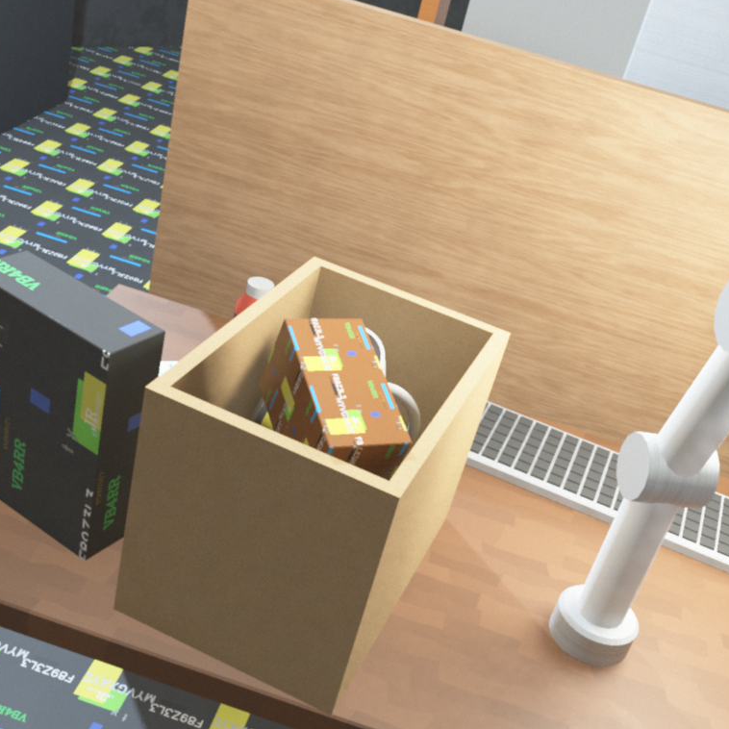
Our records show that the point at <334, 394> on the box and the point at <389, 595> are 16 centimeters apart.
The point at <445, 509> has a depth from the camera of 82 centimeters.
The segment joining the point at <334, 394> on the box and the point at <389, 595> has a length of 16 centimeters.
